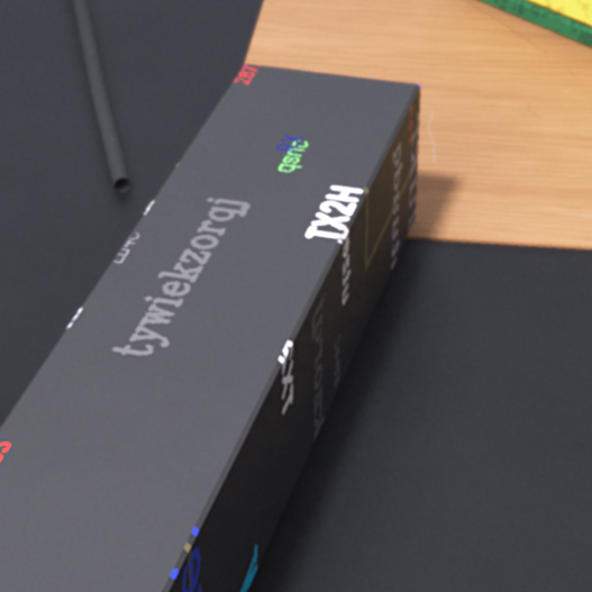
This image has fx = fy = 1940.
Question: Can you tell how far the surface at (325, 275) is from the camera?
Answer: 40.1 cm.

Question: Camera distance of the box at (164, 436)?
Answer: 35.4 cm.

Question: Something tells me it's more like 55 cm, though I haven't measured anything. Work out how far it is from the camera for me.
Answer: 35.4 cm.

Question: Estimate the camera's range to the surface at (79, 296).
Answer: 46.5 cm.

